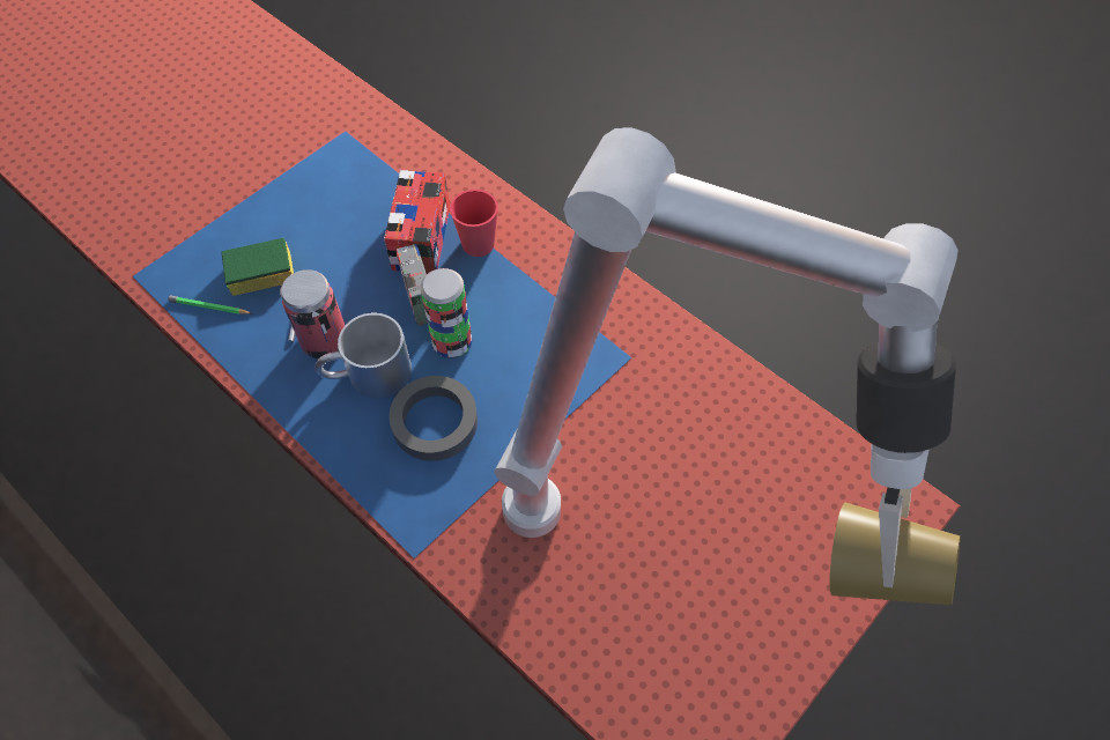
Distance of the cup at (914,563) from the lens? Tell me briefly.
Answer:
807 mm from the camera.
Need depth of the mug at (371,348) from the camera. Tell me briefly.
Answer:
1270 mm.
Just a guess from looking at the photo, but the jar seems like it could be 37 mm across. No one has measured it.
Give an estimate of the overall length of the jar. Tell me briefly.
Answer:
115 mm or so.
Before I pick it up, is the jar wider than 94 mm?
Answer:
Nope
